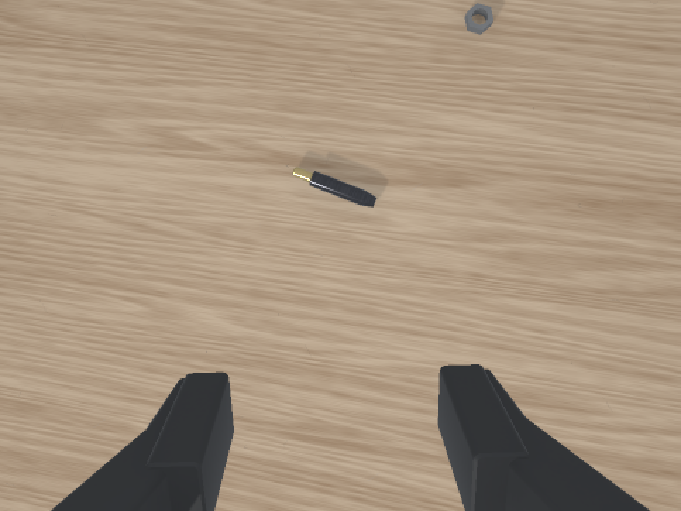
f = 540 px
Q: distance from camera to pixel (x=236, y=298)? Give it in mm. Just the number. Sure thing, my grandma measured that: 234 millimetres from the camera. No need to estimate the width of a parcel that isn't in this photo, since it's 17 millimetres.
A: 234
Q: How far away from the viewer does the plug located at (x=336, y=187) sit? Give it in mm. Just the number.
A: 223
